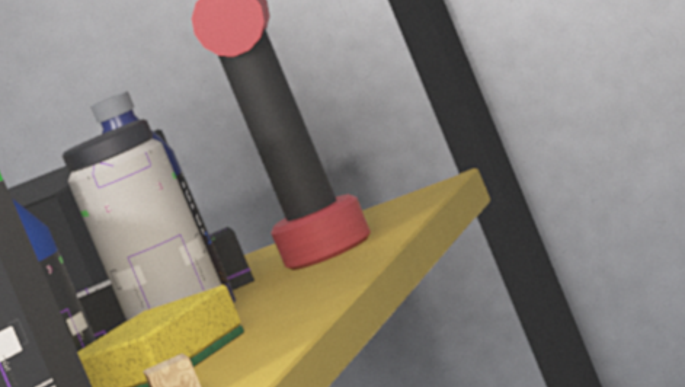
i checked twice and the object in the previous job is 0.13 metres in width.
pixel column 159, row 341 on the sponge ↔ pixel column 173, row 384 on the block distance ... 0.12 metres
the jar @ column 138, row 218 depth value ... 1.92 metres
